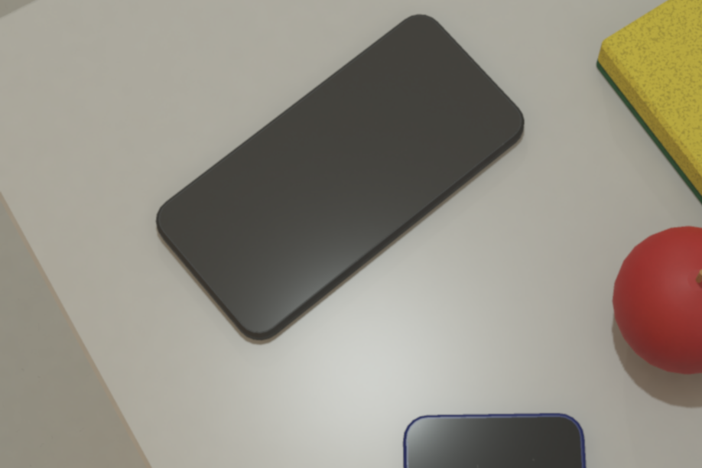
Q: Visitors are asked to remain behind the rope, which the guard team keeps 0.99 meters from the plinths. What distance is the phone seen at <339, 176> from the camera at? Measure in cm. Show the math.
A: Actual size ≈ 7.7 cm
Endpoints: (288, 108), (393, 239)
Size in pixels = √((393 - 288)² + (239 - 108)²) = 168 px
Focal length ≈ 1780 px
Depth = focal length × actual size / size in pixels = 1780 × 7.7 / 168 = 81.6 cm
